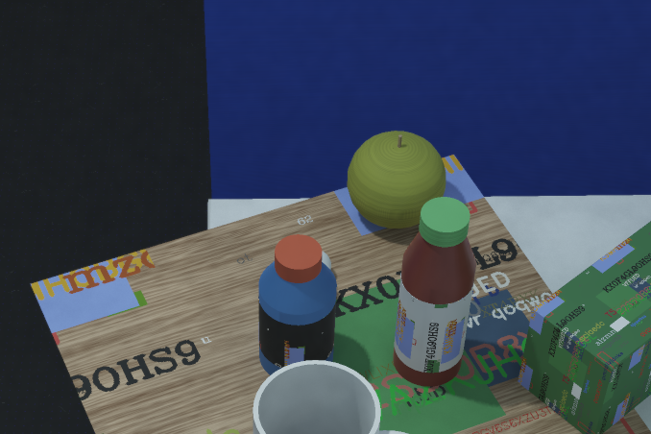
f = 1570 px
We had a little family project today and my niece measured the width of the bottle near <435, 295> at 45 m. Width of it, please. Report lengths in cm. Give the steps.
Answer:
45 m can't be right, so I'll go by the picture.
Distance ≈ 99.2 cm
Edge pixels: (399, 286), (471, 296)
Size in the image = sqrt((471 - 399)^2 + (296 - 286)^2) = 73 px
Real size = distance * size in the image / focal length = 99.2 * 73 / 1570 = 4.6 cm
